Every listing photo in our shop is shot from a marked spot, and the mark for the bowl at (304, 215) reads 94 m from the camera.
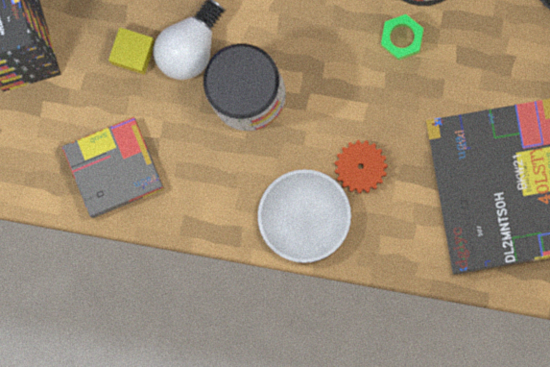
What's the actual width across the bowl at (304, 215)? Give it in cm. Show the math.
94 m can't be right, so I'll go by the picture.
Distance from the camera: about 370.2 cm
Edges: (258, 216), (349, 216)
Span in pixels = 349 - 258 = 91 px
Focal length: about 3760 px
Real span = distance from the camera * span in pixels / focal length = 370.2 * 91 / 3760 = 9.0 cm
